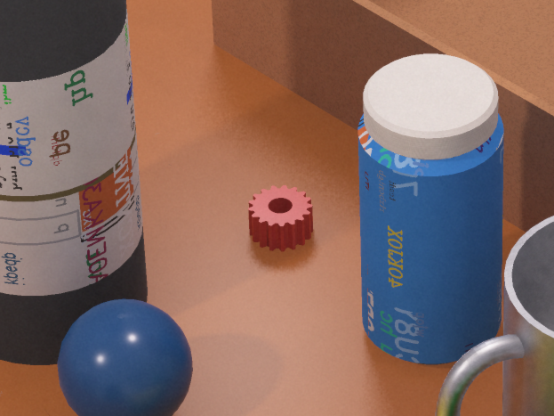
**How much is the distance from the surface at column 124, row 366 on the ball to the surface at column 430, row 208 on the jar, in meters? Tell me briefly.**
Roughly 0.14 m.

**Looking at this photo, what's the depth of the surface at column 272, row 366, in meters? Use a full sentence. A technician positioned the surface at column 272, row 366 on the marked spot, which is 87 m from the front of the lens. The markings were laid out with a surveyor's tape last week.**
I think there's been a mix-up: it looks like 1.51 m, not 87 m.

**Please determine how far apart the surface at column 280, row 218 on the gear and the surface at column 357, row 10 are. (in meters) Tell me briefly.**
~0.1 m

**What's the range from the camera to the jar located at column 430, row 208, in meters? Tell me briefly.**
Depth: 1.45 m.

